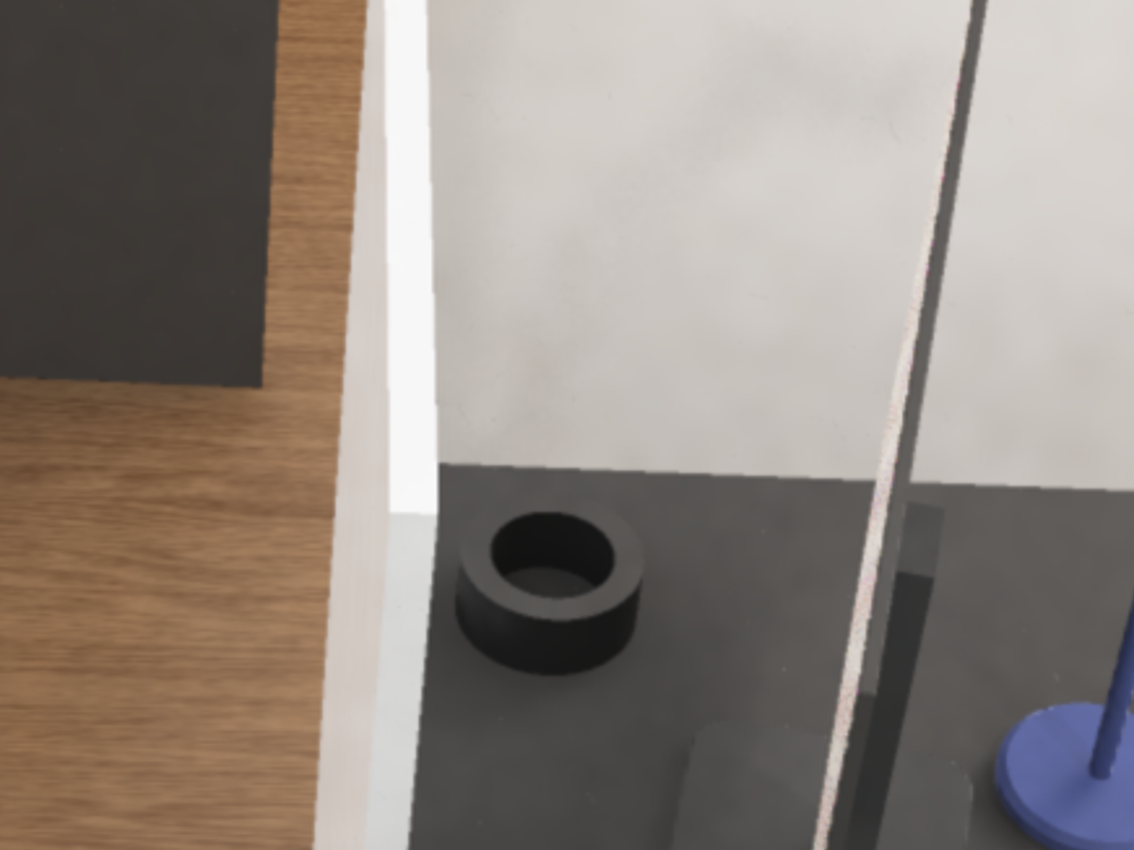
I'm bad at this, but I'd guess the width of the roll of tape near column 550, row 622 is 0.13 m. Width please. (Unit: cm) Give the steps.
Depth ≈ 223.3 cm
Opposite edges: (460, 571), (637, 596)
Apparent size = √((637 - 460)² + (596 - 571)²) = 179 px
Focal length ≈ 3730 px
True size = depth · apparent size / focal length = 223.3 · 179 / 3730 = 10.7 cm
